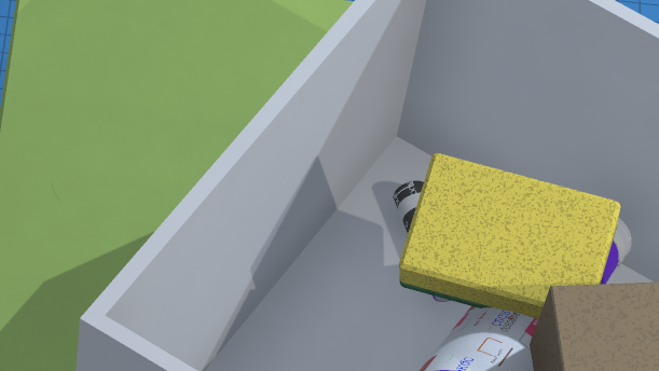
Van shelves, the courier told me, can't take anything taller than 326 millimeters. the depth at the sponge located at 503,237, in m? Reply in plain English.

I'd say 1.28 m.

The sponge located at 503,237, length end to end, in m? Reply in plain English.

Around 0.09 m, longest side.

